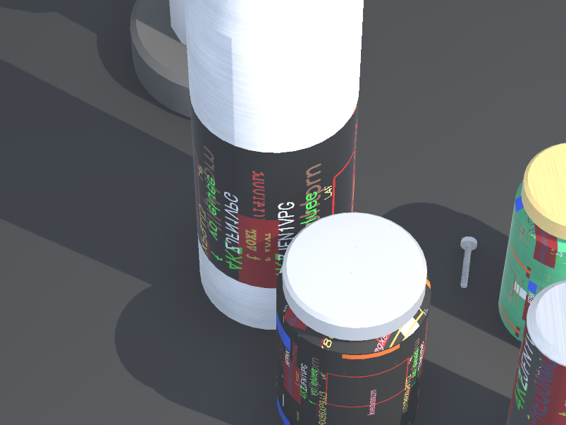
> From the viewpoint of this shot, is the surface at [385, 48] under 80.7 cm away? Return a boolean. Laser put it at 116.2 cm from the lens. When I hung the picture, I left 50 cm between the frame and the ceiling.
false
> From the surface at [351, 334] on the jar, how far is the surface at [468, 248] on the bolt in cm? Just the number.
19.3
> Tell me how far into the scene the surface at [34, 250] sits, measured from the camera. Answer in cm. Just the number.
105.8
